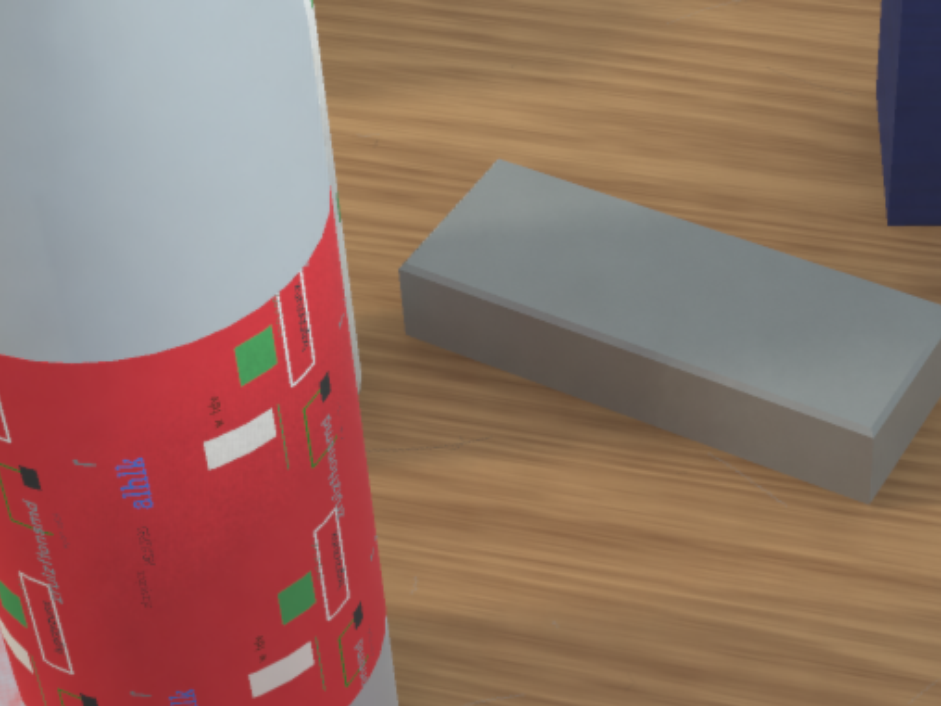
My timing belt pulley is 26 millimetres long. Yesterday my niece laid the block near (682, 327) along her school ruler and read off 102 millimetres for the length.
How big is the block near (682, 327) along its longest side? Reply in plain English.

The overall length of the block near (682, 327) works out to 102 millimetres.

